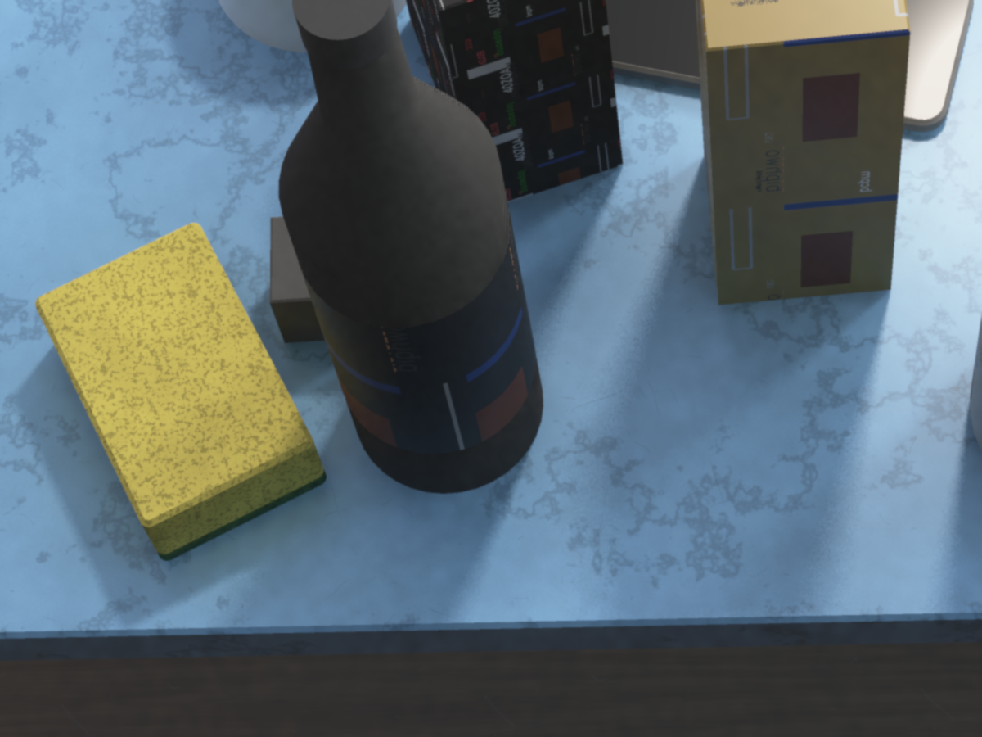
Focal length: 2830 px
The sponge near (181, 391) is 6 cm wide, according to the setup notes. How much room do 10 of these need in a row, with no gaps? 60 cm
